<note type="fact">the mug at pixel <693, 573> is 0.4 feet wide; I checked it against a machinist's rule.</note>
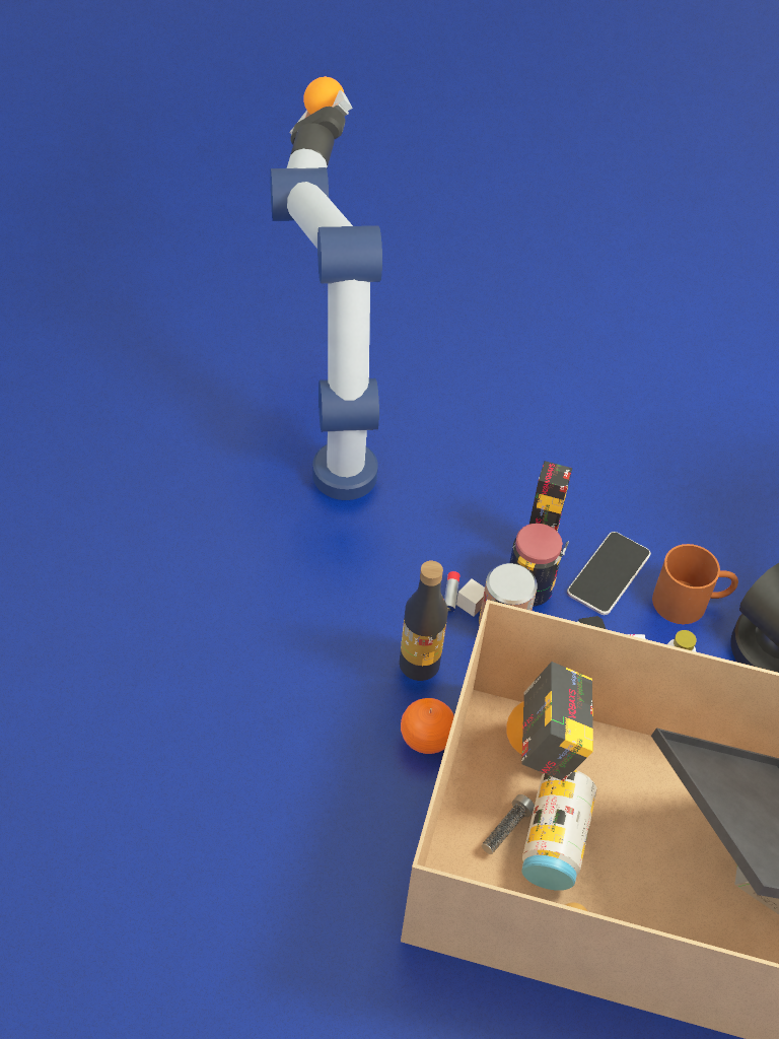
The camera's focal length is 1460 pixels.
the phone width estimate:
0.2 feet
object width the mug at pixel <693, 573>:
0.4 feet
